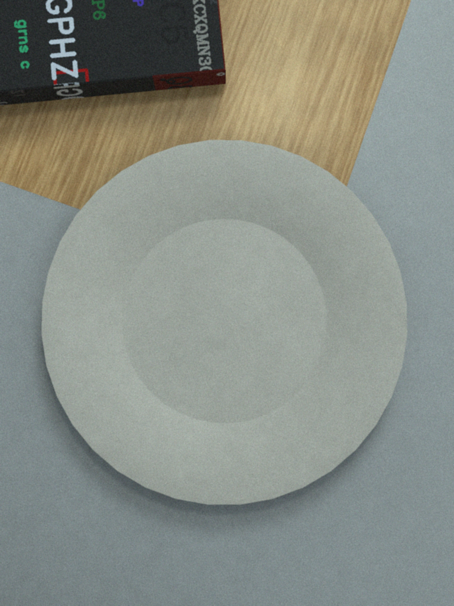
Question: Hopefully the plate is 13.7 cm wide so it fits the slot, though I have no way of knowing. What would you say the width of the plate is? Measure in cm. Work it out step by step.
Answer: Depth ≈ 48.3 cm
Edges: (42, 322), (406, 322)
Apparent size = 406 − 42 = 364 px
Focal length ≈ 850 px
True size = depth × apparent size ÷ focal length = 48.3 × 364 ÷ 850 = 20.7 cm
